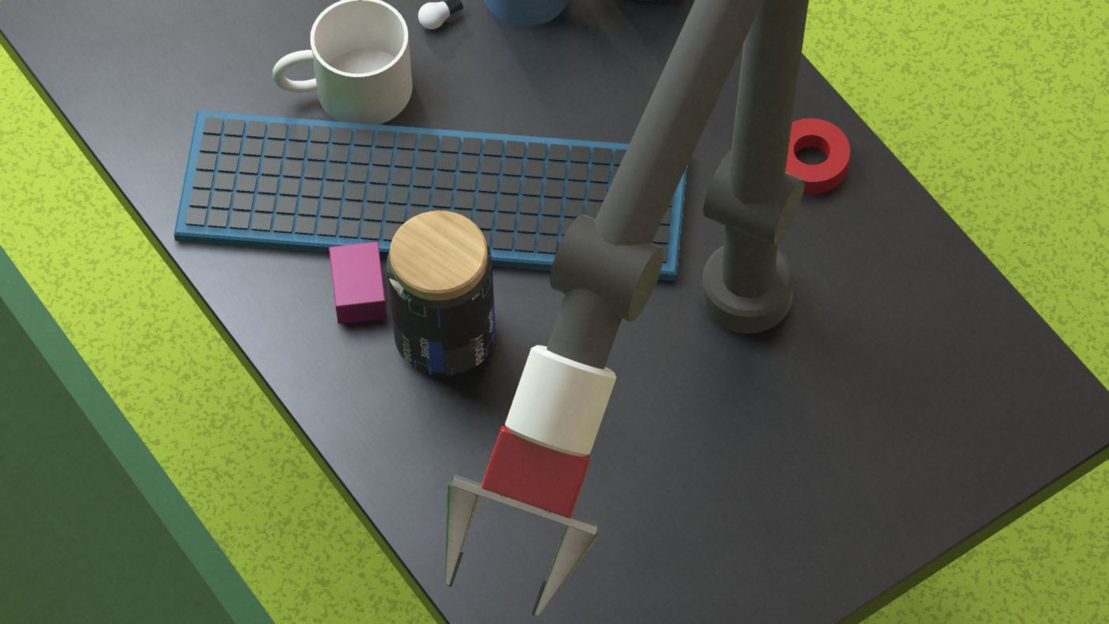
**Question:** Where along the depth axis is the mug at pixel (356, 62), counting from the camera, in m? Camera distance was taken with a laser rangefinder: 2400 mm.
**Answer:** 2.4 m

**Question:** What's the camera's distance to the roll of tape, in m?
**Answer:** 2.35 m

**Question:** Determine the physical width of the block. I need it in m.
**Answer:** 0.03 m

